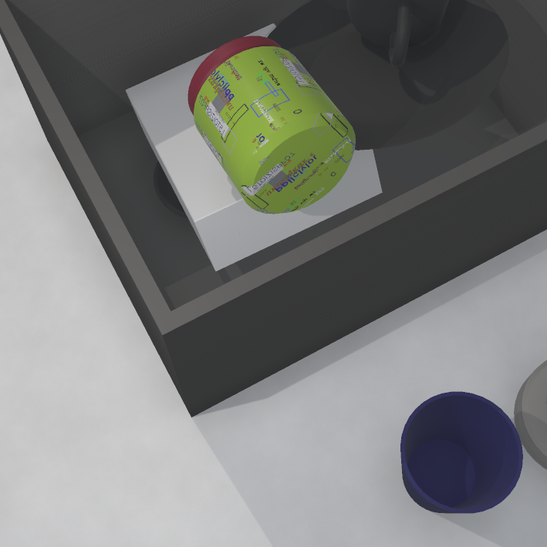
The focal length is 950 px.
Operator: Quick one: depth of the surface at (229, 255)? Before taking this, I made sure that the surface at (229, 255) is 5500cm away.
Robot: I think there's been a mix-up: it looks like 73.3cm, not 5500cm.
